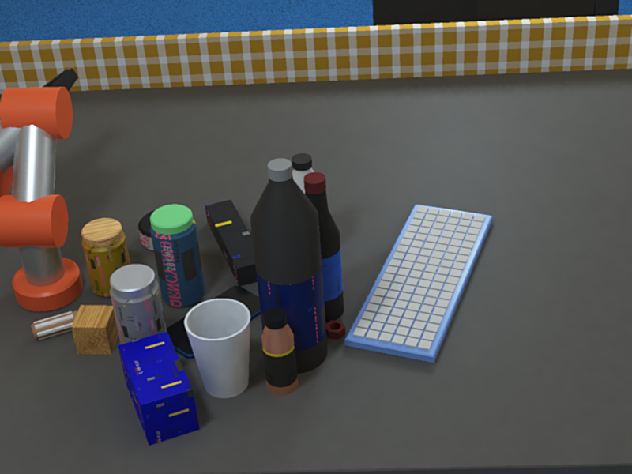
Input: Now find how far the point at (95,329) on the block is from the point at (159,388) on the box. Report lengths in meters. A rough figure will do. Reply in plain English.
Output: Close to 0.2 meters.
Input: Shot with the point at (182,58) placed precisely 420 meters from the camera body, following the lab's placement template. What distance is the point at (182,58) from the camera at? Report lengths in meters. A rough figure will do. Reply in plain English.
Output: It looks closer to 2.2 meters, so I'd double-check that 420 meters.
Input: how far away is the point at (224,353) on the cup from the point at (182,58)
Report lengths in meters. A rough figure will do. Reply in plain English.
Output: They're about 0.9 meters apart.
